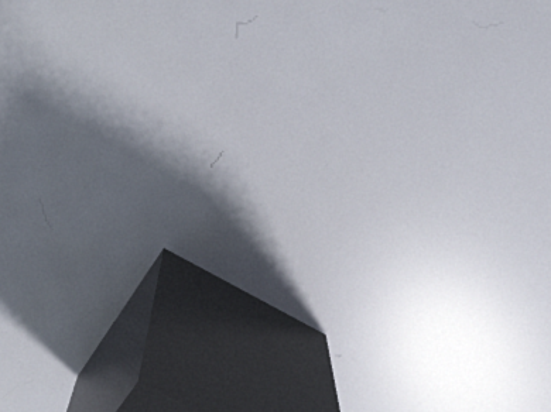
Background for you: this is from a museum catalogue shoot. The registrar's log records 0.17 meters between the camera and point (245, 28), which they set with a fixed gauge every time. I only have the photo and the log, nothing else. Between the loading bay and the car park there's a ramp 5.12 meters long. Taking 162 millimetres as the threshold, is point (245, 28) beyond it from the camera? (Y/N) Y.
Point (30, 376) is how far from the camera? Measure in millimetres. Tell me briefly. It's 216 millimetres away.
